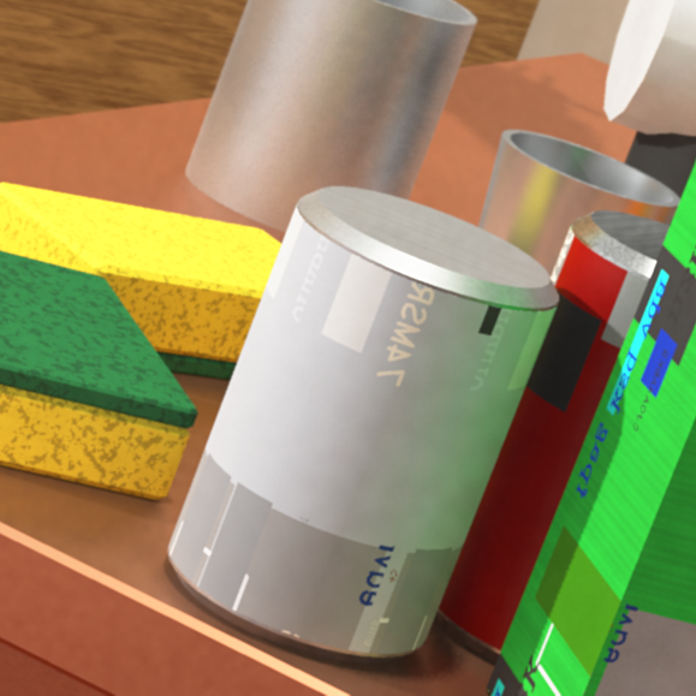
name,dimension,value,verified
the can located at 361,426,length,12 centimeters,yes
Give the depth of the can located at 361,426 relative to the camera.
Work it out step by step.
Real size = 12.0 cm, as given
Endpoints: (280, 644), (443, 212)
Size in pixels = sqrt((443 - 280)**2 + (644 - 212)**2) = 462 px
Focal length ~ 3500 px
Depth = focal length * real size / size in pixels = 3500 * 12.0 / 462 = 90.9 cm
